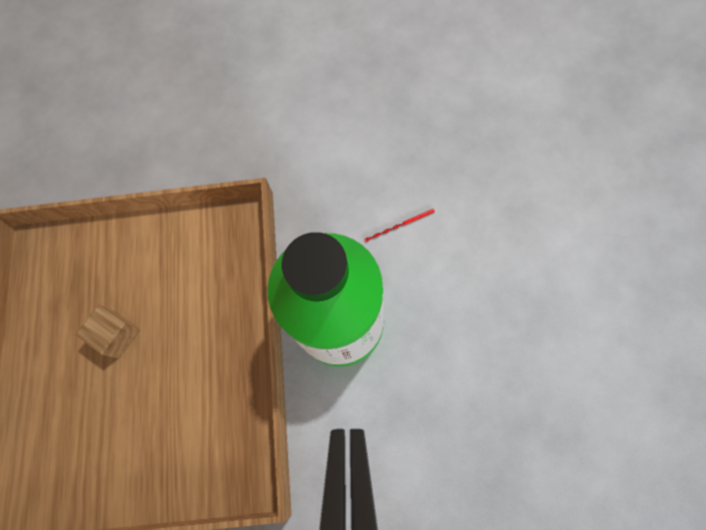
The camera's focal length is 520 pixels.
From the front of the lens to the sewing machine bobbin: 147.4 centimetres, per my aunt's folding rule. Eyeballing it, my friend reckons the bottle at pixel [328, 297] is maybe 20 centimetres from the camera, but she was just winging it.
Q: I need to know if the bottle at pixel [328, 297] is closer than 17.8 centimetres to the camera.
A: no
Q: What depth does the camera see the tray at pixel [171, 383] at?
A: approx. 35.9 centimetres
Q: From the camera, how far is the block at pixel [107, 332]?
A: approx. 34.7 centimetres
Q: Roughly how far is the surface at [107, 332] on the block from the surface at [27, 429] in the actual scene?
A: approx. 9 centimetres
